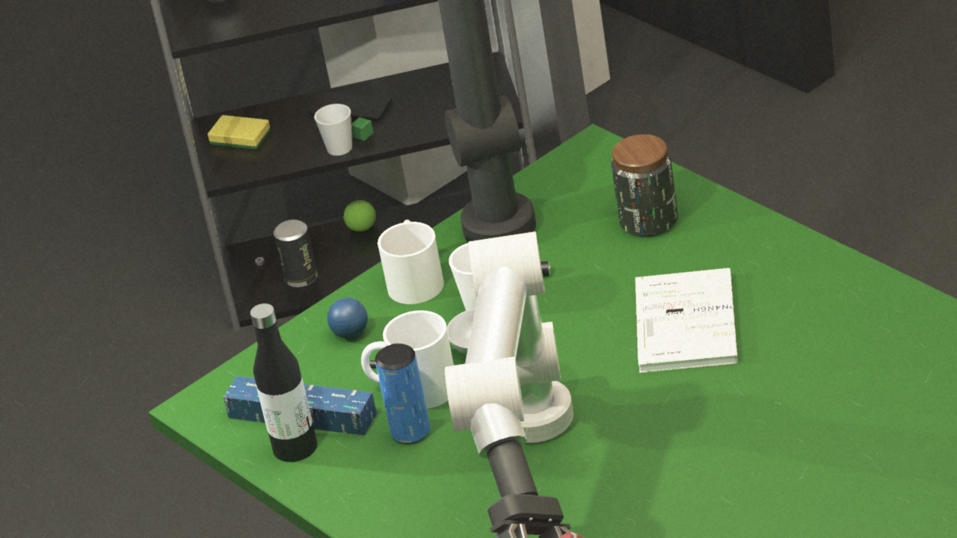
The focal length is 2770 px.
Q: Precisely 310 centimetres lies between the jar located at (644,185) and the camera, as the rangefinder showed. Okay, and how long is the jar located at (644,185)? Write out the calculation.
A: Distance from the camera ~ 310.0 cm (from the question)
Edges: (637, 134), (651, 235)
Span in the image = sqrt((651 - 637)**2 + (235 - 134)**2) = 102 px
Real span = distance from the camera * span in the image / focal length = 310.0 * 102 / 2770 = 11.4 cm
